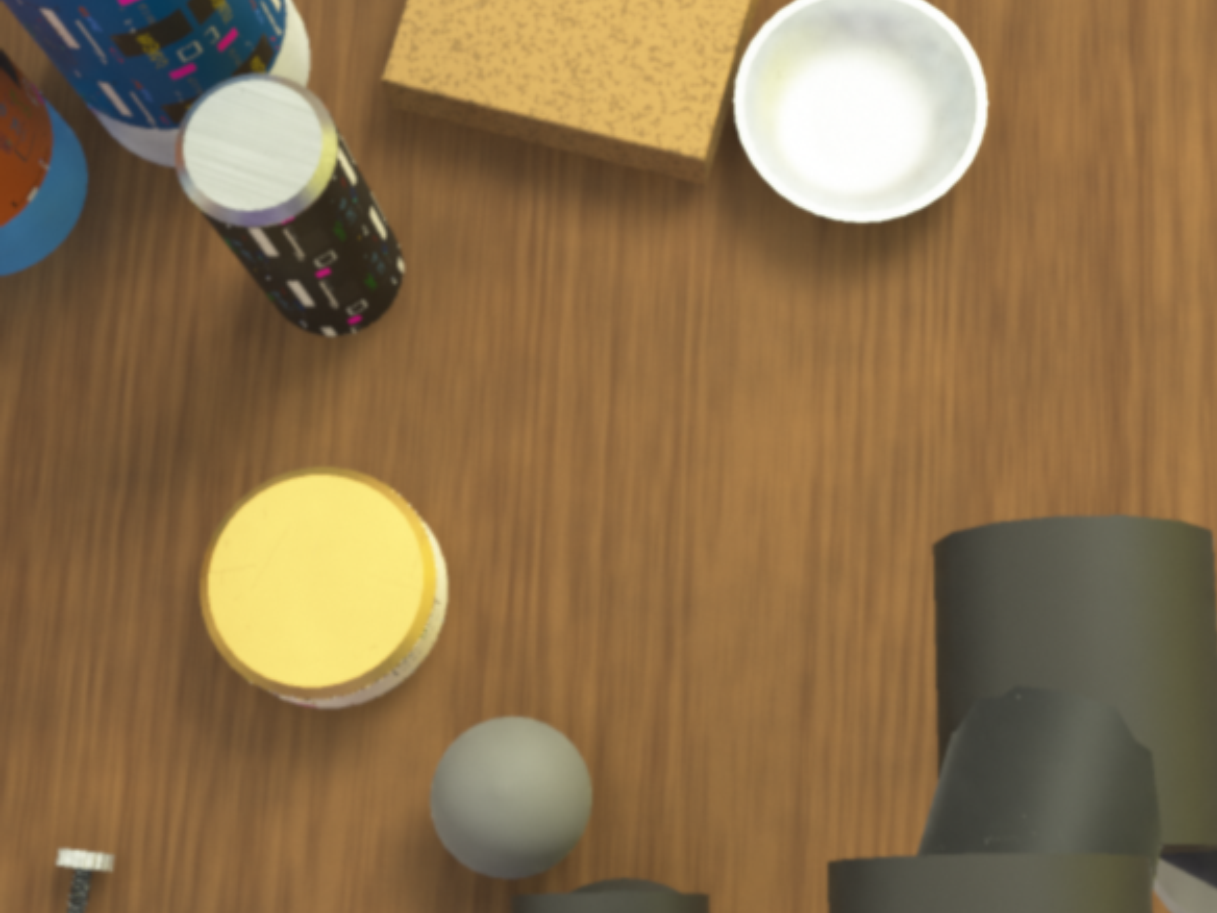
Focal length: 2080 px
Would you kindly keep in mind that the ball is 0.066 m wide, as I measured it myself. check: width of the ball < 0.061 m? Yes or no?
no

